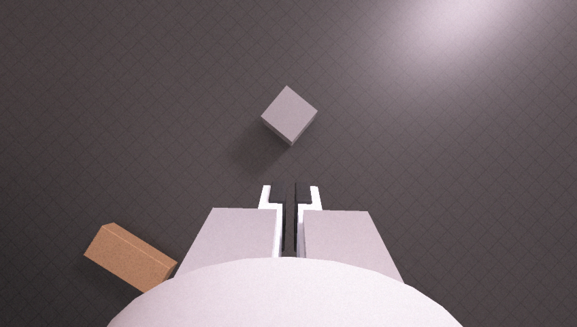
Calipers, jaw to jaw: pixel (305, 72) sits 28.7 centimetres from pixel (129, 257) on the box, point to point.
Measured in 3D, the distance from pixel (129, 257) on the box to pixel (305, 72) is 28.7 centimetres.
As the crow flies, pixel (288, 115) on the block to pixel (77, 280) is 30.7 centimetres.
